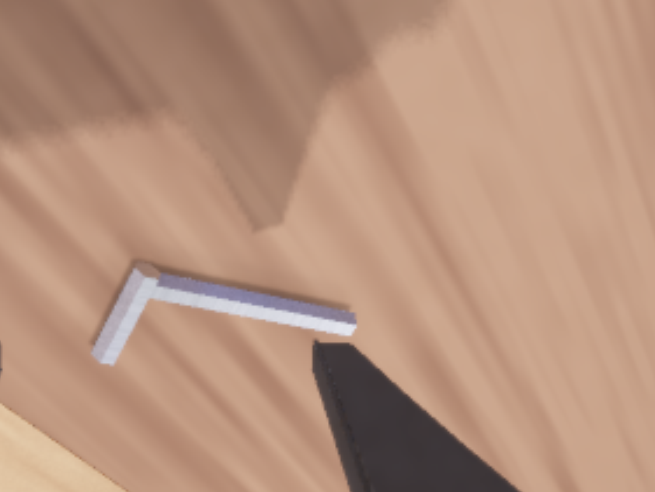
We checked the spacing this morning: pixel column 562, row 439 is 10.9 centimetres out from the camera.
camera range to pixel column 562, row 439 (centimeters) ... 10.9
